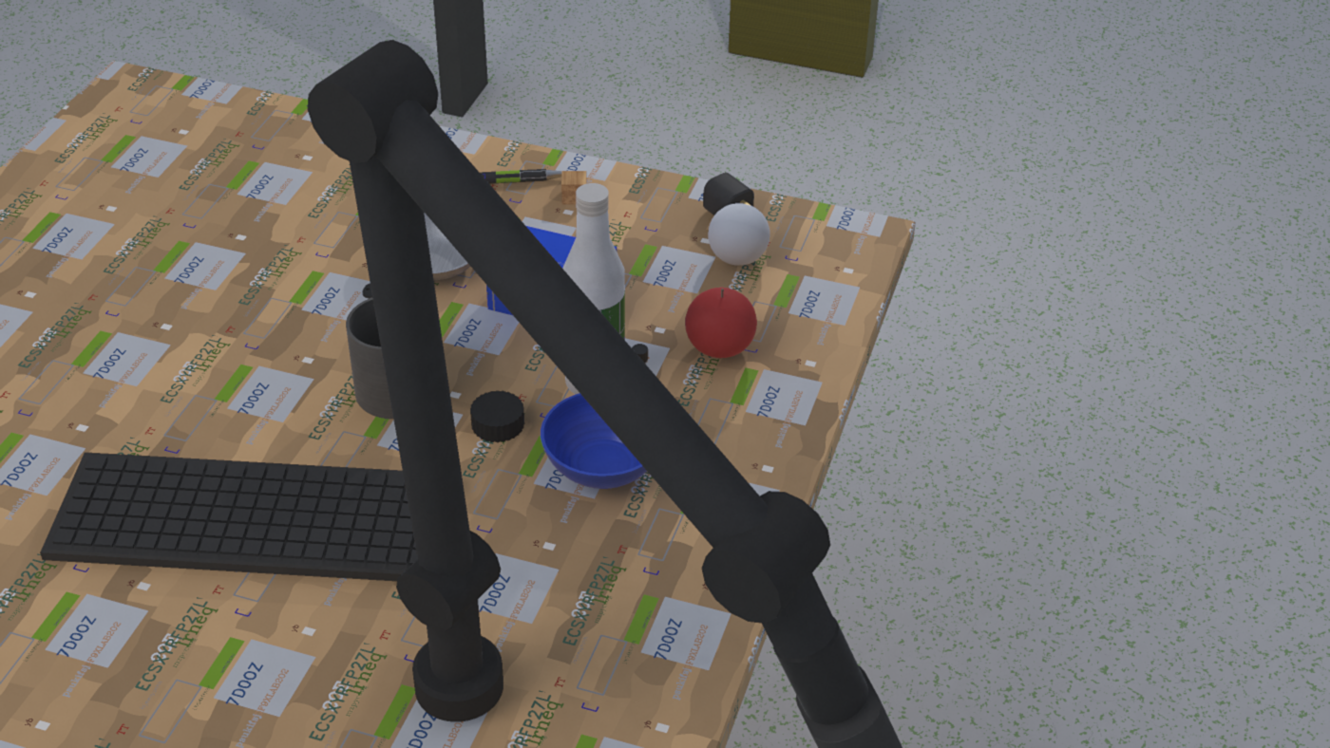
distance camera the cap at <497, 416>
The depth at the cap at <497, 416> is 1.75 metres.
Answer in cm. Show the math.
Distance from the camera ≈ 175.0 cm (as stated)
There's nothing to calculate: the depth is 175.0 cm.
